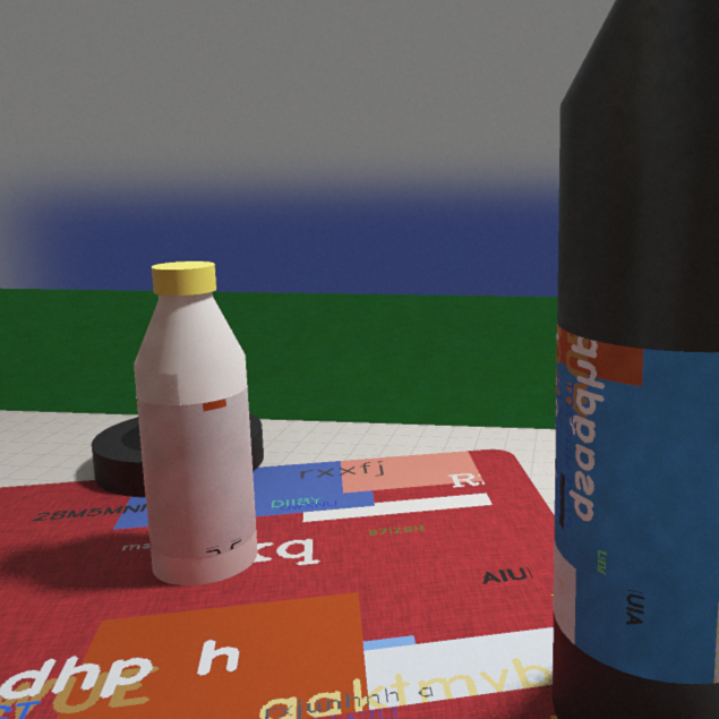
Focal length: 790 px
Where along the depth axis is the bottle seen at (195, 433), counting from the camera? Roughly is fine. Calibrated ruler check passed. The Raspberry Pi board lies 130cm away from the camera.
39cm.

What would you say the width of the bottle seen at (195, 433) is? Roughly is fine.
5cm.

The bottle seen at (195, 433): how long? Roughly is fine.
17cm.

